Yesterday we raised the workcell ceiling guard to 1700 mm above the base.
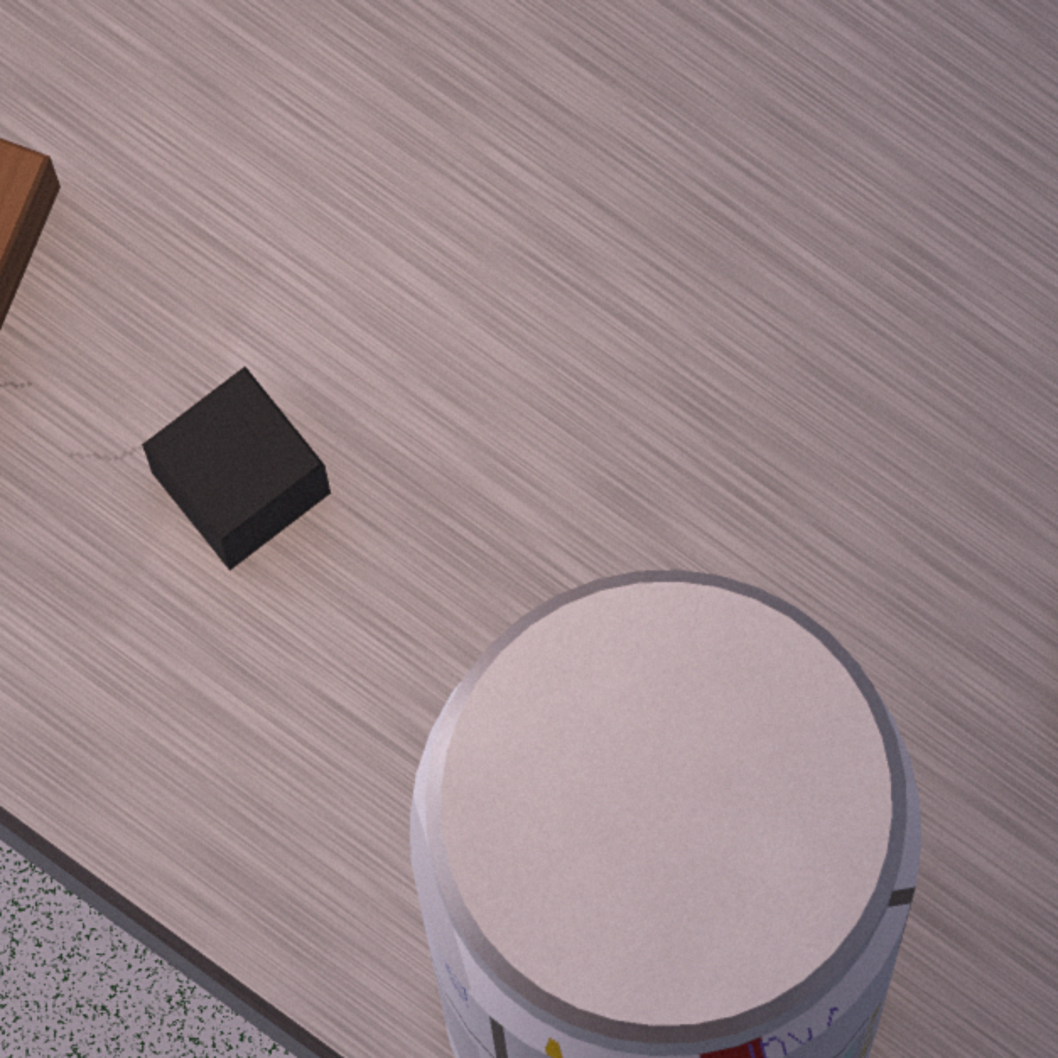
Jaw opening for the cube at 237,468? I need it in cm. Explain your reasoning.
Depth ≈ 89.3 cm
Endpoints: (182, 512), (290, 425)
Apparent size = √((290 - 182)² + (512 - 425)²) = 139 px
Focal length ≈ 6010 px
Physical size = depth × apparent size / focal length = 89.3 × 139 / 6010 = 2.1 cm
